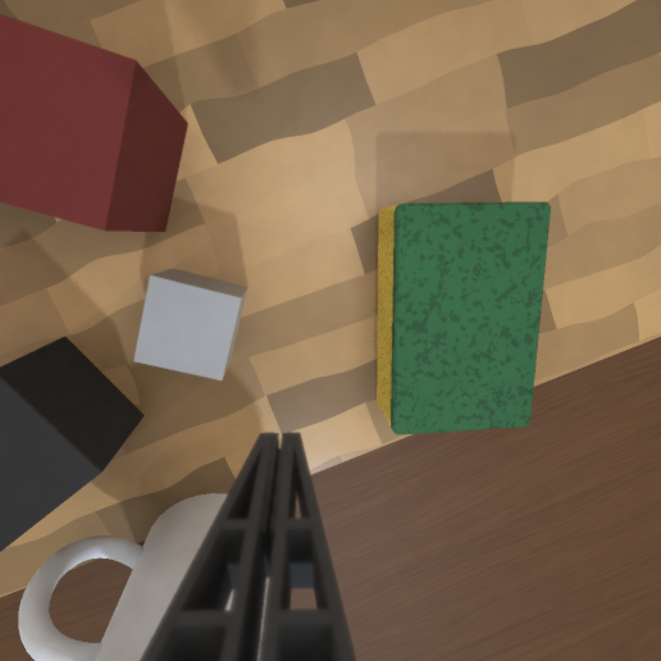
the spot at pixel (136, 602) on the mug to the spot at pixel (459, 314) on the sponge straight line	17.9 cm
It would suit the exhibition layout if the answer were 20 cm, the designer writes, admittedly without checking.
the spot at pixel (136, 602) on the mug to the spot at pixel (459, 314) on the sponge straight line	17.9 cm
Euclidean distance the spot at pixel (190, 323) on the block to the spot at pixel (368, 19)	15.6 cm
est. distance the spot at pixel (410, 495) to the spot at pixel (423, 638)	10.5 cm
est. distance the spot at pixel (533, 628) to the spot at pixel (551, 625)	1.2 cm
